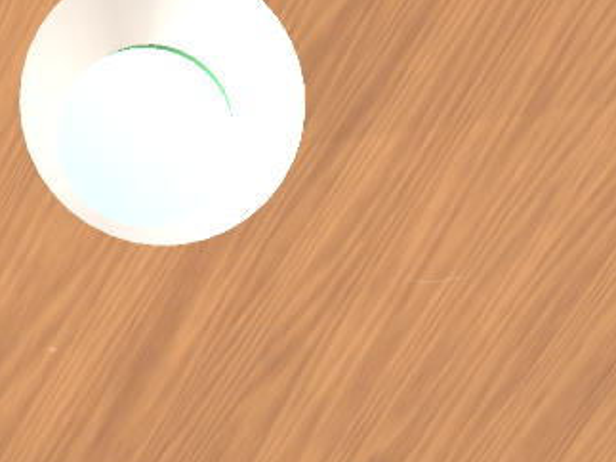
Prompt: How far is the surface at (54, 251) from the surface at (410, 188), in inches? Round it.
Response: Around 5 inches.

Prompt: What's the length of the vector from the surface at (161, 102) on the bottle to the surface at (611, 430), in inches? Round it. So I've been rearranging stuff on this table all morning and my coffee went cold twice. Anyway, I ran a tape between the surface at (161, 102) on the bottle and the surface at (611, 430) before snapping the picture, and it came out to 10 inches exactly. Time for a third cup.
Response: Straight line: 10 inches.

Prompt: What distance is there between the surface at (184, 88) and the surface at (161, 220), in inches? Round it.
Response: Straight line: 1 inch.

